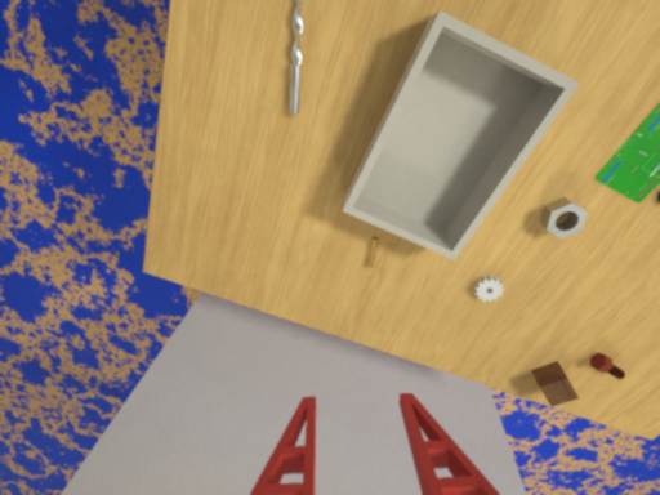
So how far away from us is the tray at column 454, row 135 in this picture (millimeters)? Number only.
338
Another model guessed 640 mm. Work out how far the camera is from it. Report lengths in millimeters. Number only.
338
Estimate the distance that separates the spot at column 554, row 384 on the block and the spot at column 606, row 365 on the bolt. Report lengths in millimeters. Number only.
60
